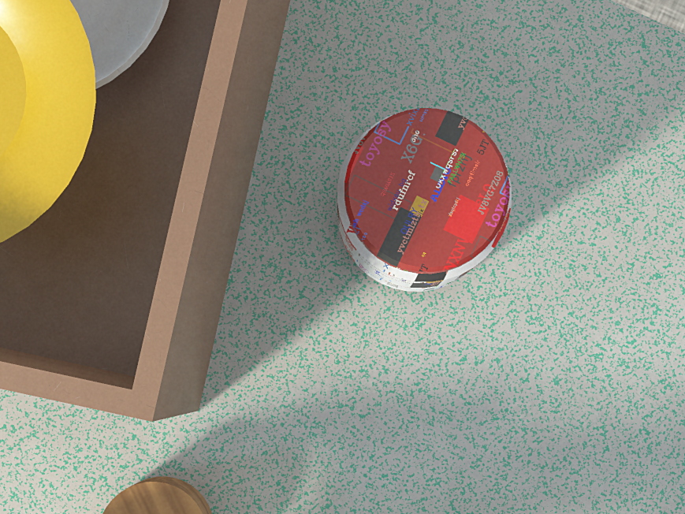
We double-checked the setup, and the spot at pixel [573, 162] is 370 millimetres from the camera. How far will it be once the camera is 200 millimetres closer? 170 millimetres
